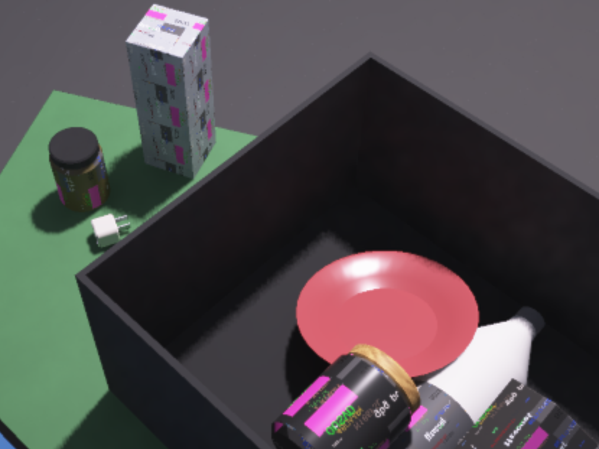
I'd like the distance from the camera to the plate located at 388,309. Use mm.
976 mm.
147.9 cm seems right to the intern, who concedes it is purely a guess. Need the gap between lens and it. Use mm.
976 mm.
